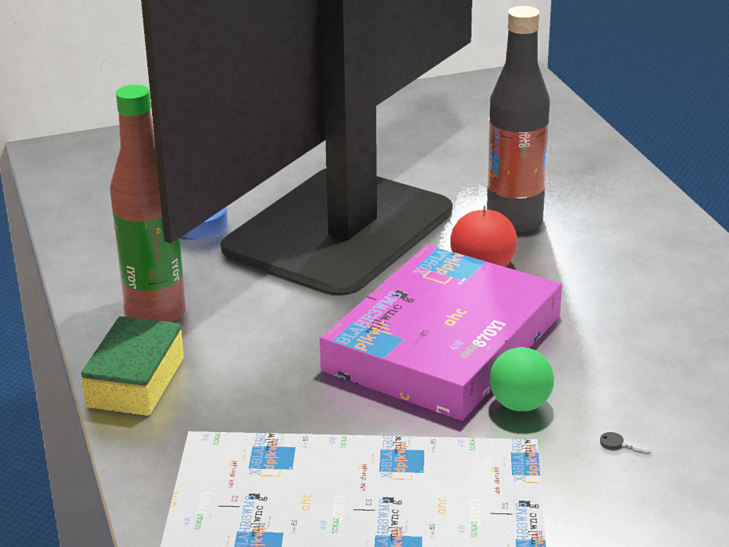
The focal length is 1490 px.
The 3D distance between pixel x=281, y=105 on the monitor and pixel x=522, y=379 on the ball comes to 36 cm.
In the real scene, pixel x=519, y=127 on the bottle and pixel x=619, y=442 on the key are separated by 38 cm, point to point.
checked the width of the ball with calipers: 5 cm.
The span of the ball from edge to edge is 5 cm.
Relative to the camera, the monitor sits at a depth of 132 cm.
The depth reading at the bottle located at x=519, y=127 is 140 cm.
